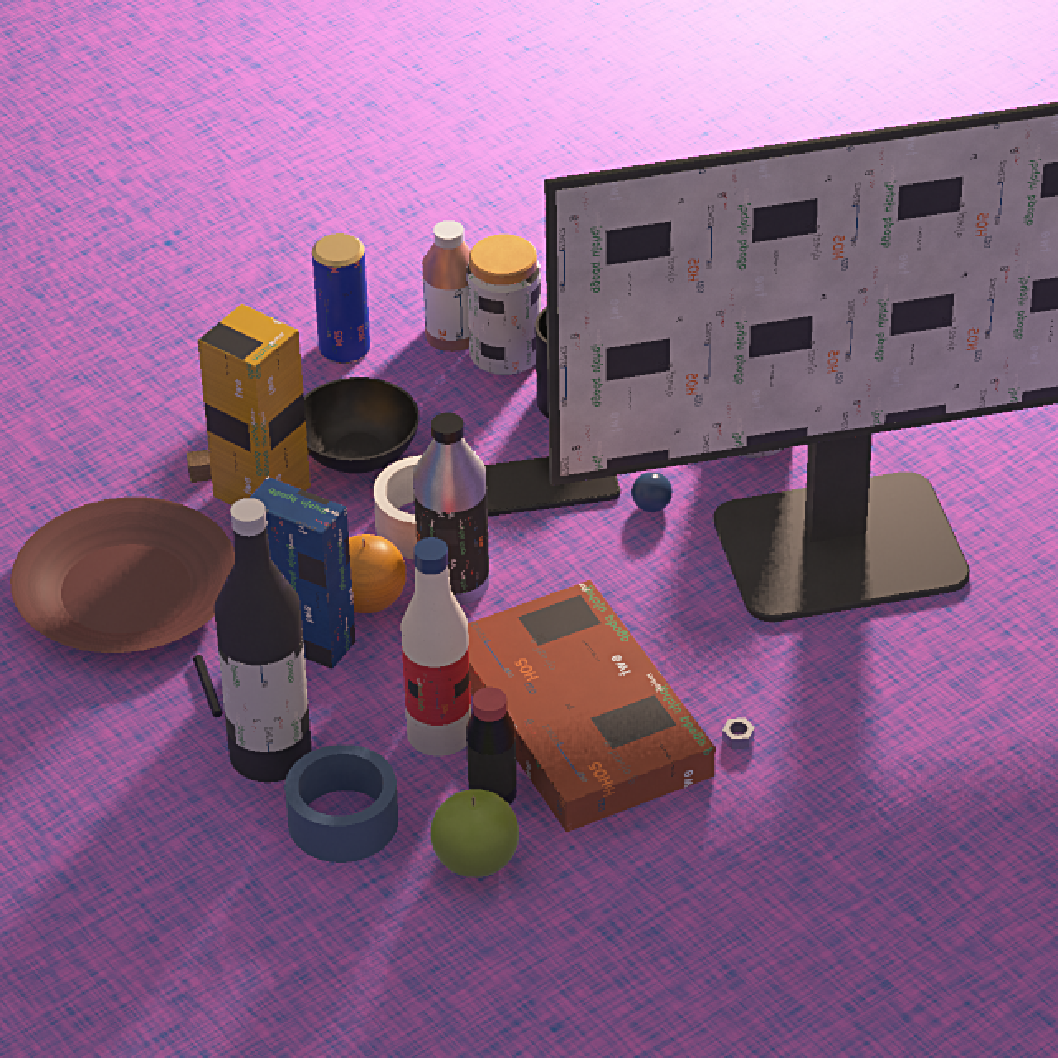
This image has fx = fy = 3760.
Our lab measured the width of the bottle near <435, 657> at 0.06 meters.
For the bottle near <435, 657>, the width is 0.06 meters.
